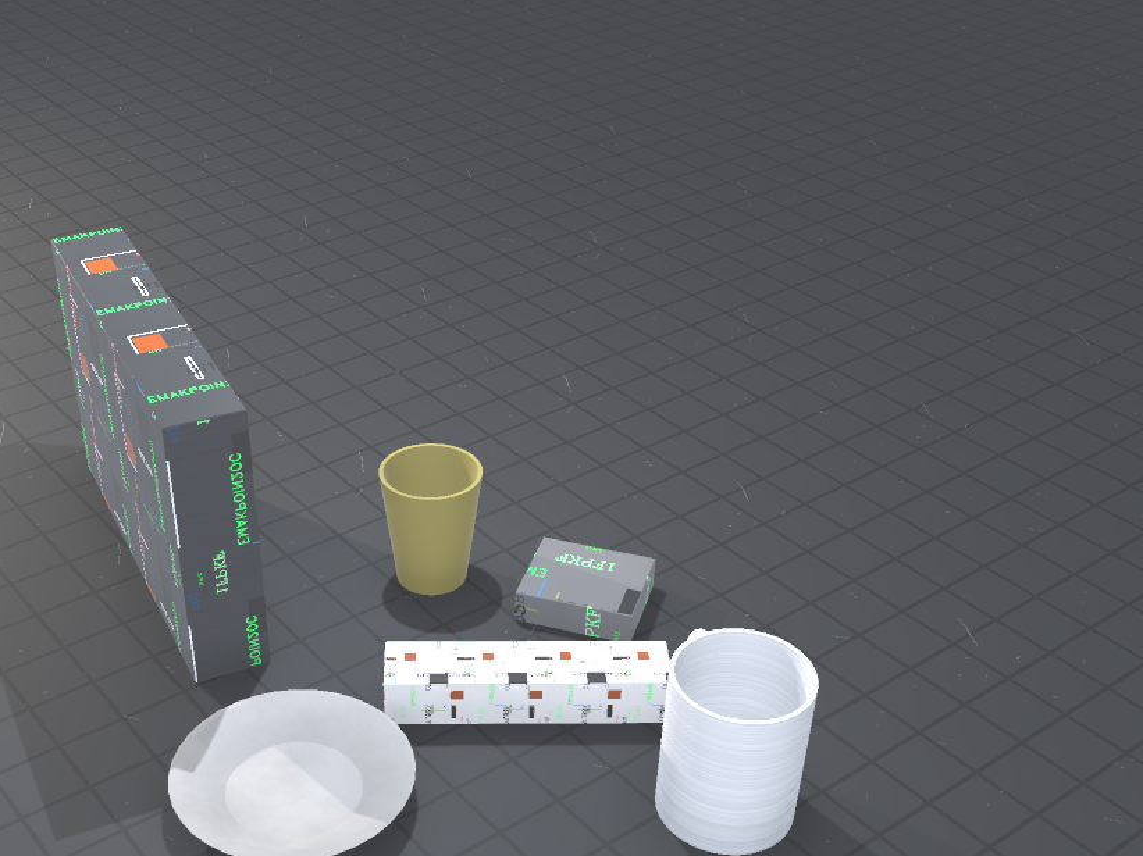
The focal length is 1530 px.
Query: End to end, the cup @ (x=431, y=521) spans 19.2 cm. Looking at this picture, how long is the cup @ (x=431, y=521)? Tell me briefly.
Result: I'll go with the given 19.2 cm.
